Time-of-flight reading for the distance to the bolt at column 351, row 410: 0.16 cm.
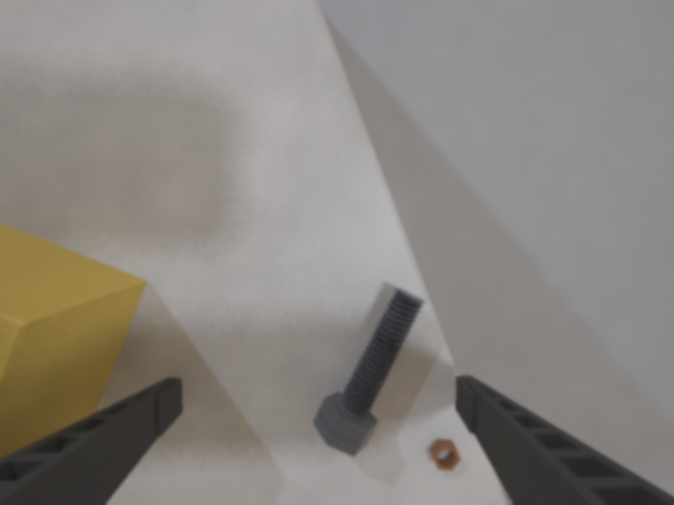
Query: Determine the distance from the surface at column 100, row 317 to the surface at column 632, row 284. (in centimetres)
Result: roughly 98.6 cm
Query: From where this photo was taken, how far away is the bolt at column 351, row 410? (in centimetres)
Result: It looks closer to 13 cm, so I'd double-check that 0.16 cm.
